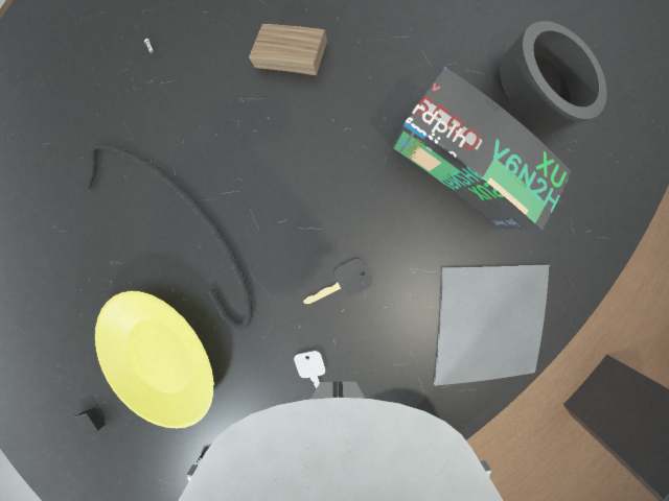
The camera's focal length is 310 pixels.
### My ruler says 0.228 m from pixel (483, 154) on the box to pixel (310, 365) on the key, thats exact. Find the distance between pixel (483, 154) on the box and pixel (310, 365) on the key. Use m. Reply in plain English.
It's 0.228 m.

